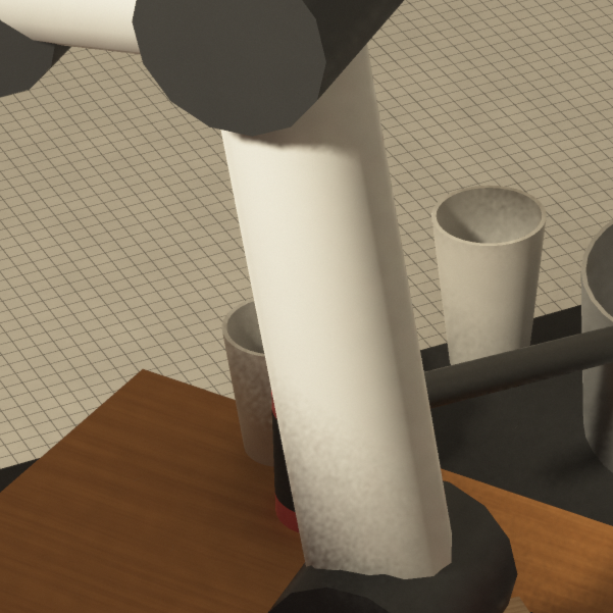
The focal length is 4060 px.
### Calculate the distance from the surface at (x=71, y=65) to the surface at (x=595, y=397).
2.44m

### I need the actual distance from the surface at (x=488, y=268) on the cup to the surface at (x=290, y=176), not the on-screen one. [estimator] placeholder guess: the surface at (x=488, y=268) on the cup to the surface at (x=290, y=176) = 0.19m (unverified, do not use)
0.56m

